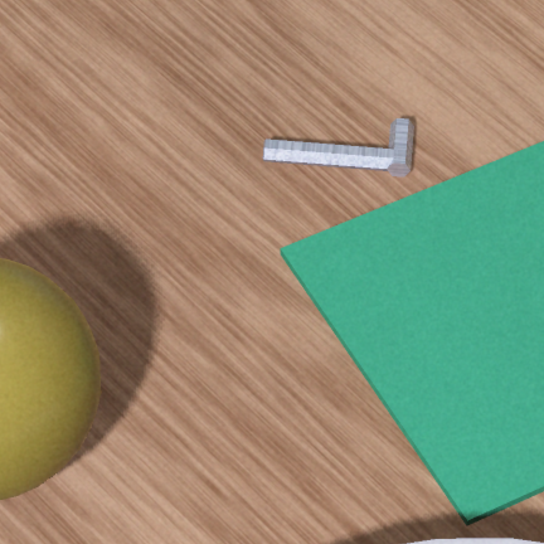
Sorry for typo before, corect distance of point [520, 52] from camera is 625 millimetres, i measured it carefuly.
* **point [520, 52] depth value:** 625 millimetres
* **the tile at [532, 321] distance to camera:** 575 millimetres
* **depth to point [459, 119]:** 612 millimetres
